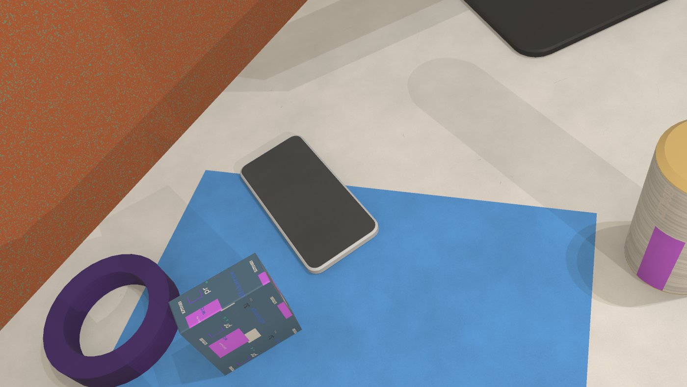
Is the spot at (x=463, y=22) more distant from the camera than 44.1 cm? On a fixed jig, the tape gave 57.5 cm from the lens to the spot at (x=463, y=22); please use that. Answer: yes
